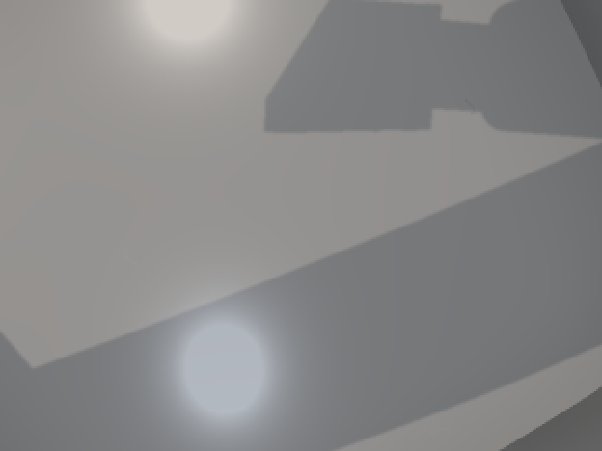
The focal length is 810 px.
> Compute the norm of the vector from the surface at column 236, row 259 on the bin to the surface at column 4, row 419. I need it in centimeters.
Roughly 8 centimeters.
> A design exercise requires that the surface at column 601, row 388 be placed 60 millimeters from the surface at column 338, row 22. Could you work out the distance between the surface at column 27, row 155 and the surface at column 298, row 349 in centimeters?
It comes to 8.7 centimeters.
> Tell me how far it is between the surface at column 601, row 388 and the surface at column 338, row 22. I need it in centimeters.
Estimated: 13.5 centimeters.
